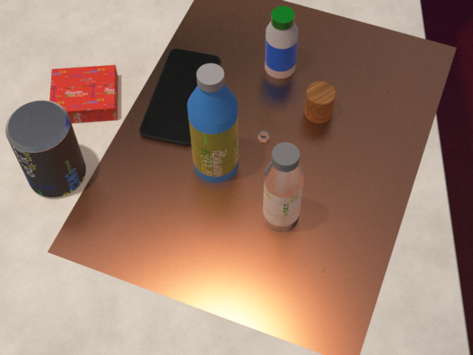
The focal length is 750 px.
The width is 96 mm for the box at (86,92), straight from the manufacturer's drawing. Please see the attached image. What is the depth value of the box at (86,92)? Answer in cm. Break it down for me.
Real size ≈ 9.6 cm (from the question)
Edges: (50, 96), (118, 92)
Apparent size = √((118 − 50)² + (96 − 92)²) = 68 px
Distance from the camera = focal length × real size / apparent size = 750 × 9.6 / 68 = 105.9 cm
